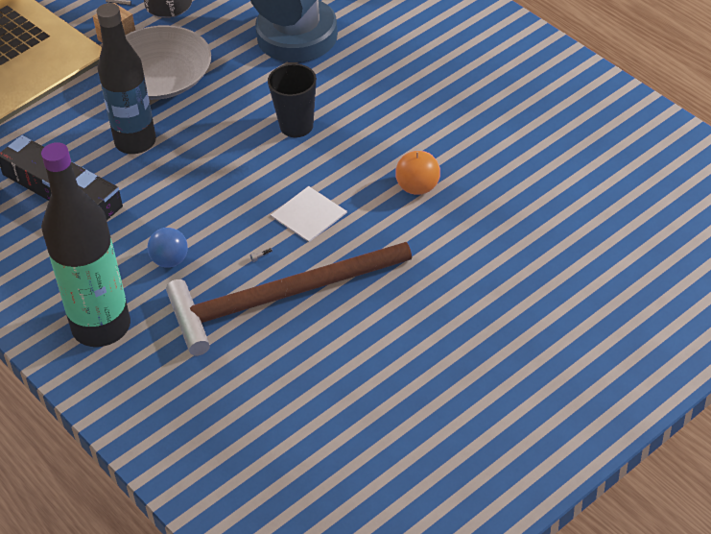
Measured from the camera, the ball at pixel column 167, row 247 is 1.94 m away.
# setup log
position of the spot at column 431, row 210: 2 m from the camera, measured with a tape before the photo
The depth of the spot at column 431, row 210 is 2 m.
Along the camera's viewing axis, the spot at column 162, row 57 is 2.23 m out.
